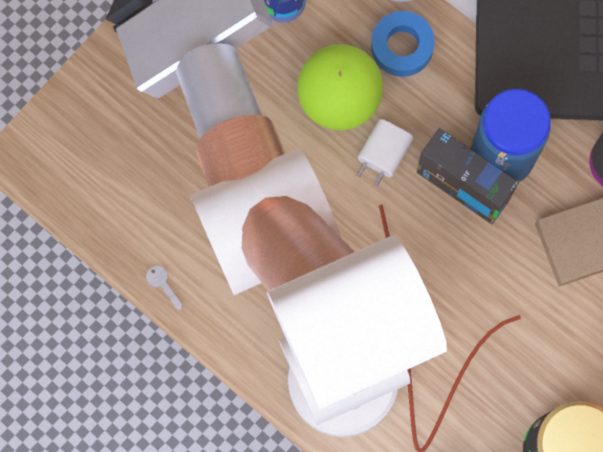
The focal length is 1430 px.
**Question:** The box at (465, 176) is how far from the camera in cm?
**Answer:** 130.1 cm

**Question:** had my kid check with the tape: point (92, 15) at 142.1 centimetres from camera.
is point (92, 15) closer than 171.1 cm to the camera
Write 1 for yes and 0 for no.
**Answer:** 1

